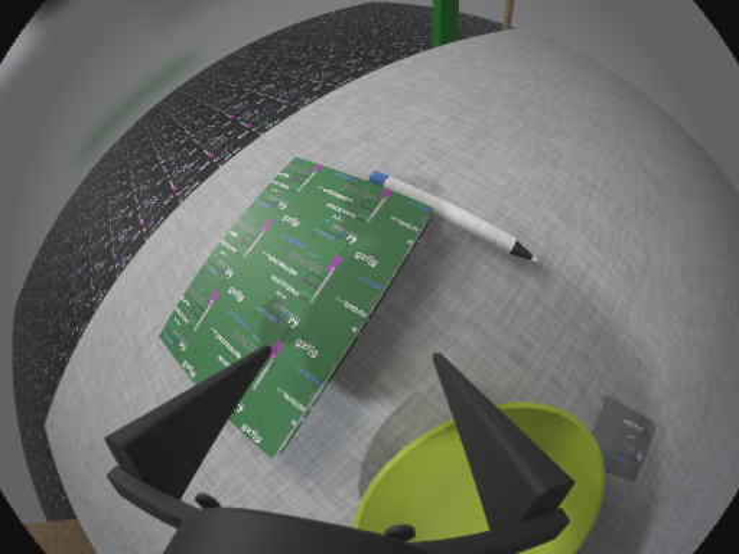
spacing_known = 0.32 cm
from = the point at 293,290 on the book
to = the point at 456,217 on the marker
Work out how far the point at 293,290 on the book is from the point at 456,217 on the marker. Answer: I think there's been a mix-up: it looks like 12.7 cm, not 0.32 cm.
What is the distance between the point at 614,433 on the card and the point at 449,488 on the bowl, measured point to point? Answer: 13.8 cm.
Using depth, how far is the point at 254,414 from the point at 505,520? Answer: 14.9 cm.
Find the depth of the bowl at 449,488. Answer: 12.1 cm.
